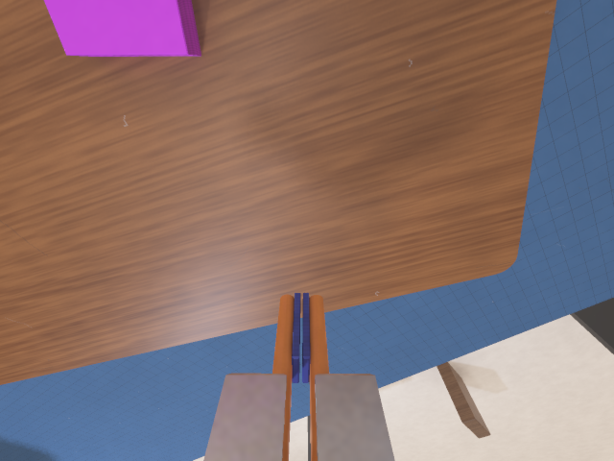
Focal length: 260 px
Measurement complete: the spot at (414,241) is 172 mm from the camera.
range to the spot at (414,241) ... 172 mm
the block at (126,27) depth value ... 97 mm
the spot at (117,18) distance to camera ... 96 mm
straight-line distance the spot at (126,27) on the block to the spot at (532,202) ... 222 mm
